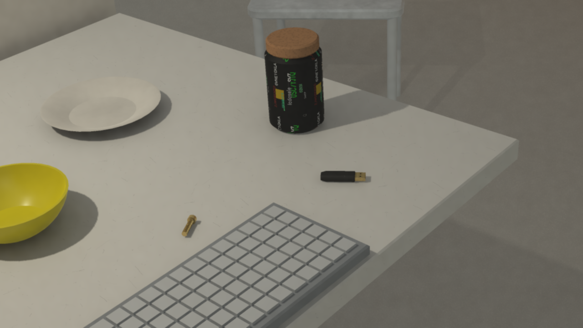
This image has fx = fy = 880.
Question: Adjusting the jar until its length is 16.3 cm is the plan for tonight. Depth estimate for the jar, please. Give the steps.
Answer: Real span ≈ 13.0 cm
Opposite edges: (292, 27), (296, 133)
Span in pixels = √((296 − 292)² + (133 − 27)²) = 106 px
Distance from the camera = focal length × real span ÷ span in pixels = 880 × 13.0 ÷ 106 = 107.9 cm
